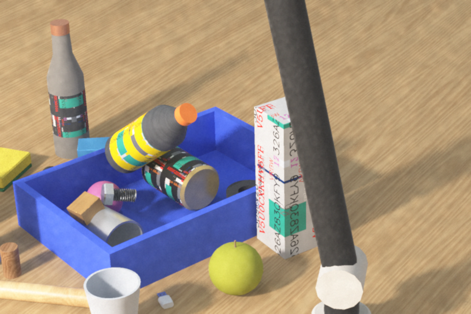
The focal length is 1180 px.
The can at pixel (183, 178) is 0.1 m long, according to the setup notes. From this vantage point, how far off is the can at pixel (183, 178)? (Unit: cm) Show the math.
Physical size ~ 10.0 cm, as given
Opposite edges: (155, 159), (214, 197)
Size in the image = sqrt((214 - 155)**2 + (197 - 159)**2) = 70 px
Distance = focal length * physical size / size in the image = 1180 * 10.0 / 70 = 168.6 cm
